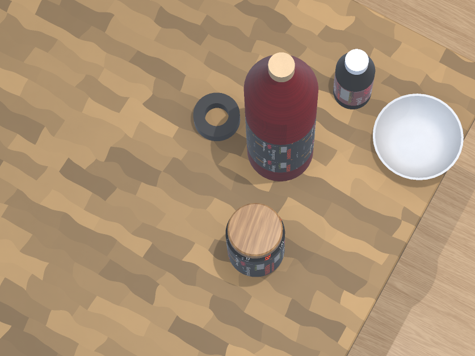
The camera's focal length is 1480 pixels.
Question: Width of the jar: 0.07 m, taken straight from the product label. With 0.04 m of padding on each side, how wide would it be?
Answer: 0.15 m

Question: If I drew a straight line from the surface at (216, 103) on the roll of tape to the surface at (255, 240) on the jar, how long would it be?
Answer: 0.23 m

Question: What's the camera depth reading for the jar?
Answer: 1.77 m

